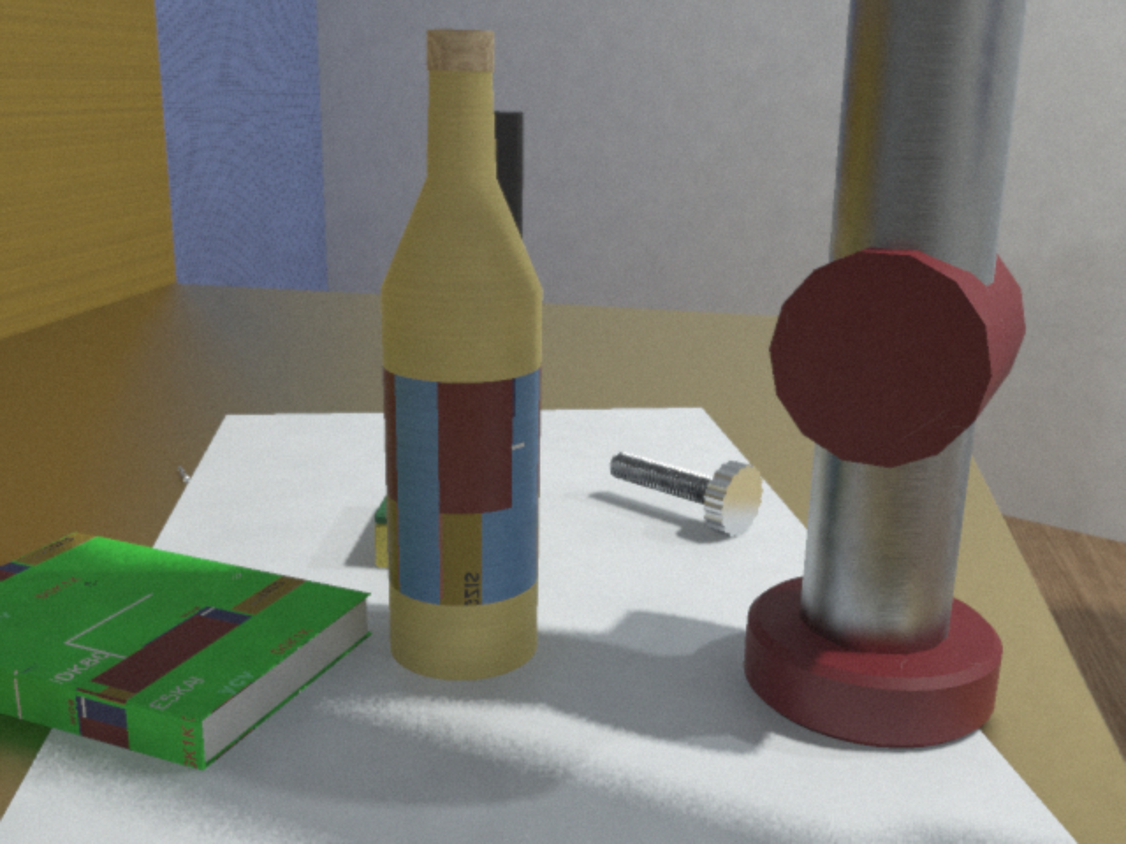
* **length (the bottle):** 300 mm
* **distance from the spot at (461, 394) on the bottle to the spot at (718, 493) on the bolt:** 257 mm
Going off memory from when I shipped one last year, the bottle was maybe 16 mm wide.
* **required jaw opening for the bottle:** 73 mm
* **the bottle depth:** 515 mm
